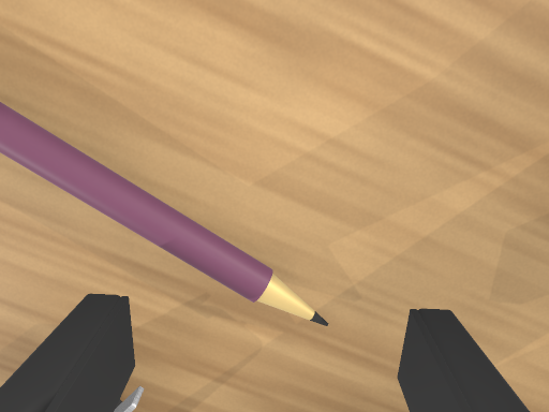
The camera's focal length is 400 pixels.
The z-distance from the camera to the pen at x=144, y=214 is 93 millimeters.
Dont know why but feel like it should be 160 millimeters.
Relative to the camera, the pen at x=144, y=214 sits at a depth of 93 millimeters.
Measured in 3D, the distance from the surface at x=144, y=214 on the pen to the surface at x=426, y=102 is 69 millimeters.
